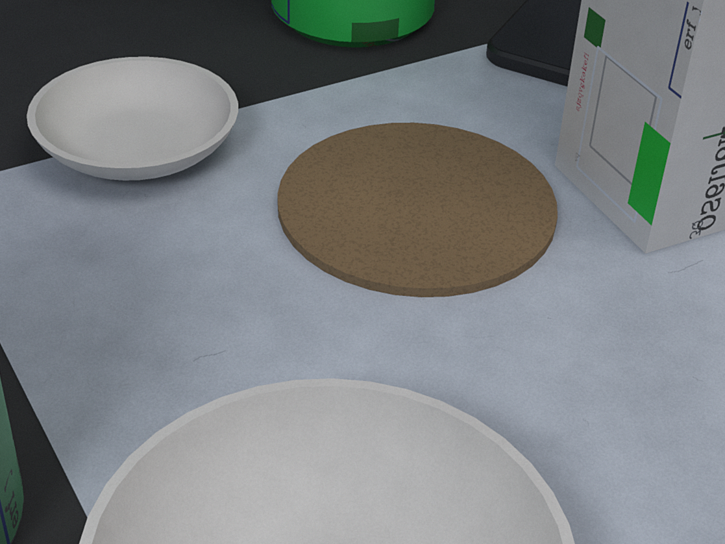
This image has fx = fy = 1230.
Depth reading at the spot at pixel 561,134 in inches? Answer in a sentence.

In camera coordinates, the spot at pixel 561,134 has a depth of 18.6 inches.

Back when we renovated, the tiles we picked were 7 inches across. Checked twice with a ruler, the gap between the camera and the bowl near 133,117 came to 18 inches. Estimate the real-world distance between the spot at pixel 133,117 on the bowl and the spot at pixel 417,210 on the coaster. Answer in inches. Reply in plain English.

Straight-line distance, the spot at pixel 133,117 on the bowl to the spot at pixel 417,210 on the coaster: 4.6 inches.

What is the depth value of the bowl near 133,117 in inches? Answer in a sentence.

The scene depth at the bowl near 133,117 is 18 inches.

